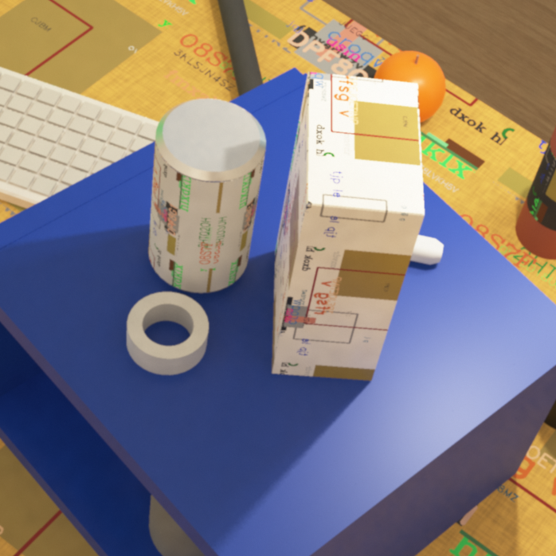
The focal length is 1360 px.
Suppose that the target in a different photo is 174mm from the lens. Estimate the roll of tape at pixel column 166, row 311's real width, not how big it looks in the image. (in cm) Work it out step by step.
Depth ≈ 84.7 cm
Edges: (127, 333), (207, 333)
Size in the image = 207 − 127 = 80 px
Real size = depth × size in the image / focal length = 84.7 × 80 / 1360 = 5.0 cm
